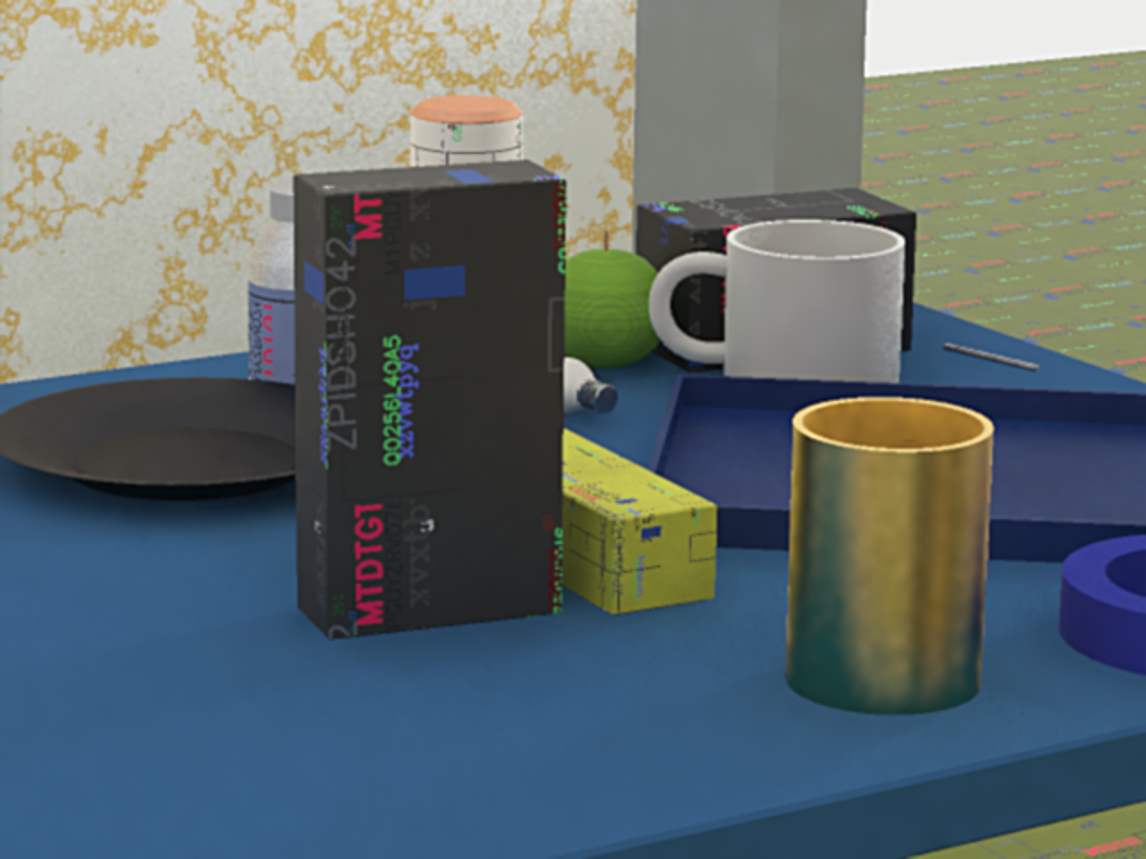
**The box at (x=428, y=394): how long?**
18 cm

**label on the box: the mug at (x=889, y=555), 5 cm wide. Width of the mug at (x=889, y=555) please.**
5 cm

